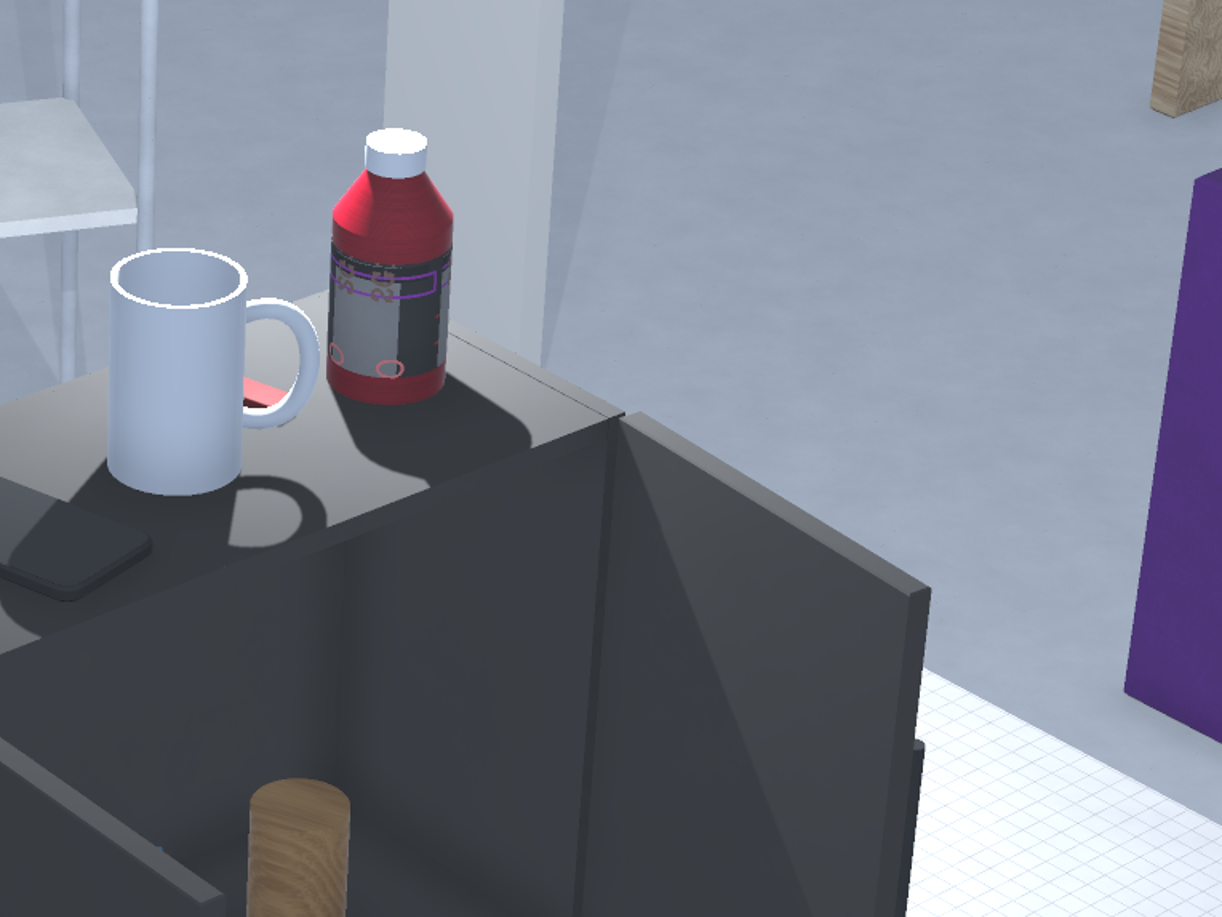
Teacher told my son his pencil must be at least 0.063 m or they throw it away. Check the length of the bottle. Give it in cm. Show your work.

Distance from the camera: about 239.4 cm
Edge pixels: (383, 404), (397, 129)
Span in pixels = sqrt((397 - 383)^2 + (404 - 129)^2) = 275 px
Focal length: about 4840 px
True span = distance from the camera * span in pixels / focal length = 239.4 * 275 / 4840 = 13.6 cm
